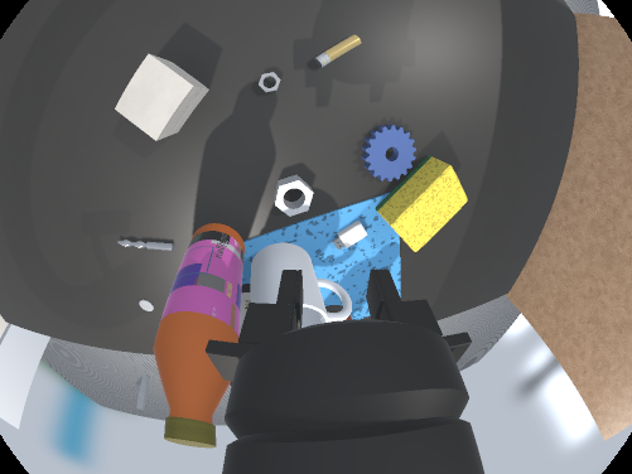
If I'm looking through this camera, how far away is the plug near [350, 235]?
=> Around 0.249 metres
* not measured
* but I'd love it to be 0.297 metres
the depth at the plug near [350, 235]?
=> Around 0.249 metres
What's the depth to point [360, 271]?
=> Around 0.295 metres
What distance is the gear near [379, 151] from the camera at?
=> Around 0.205 metres
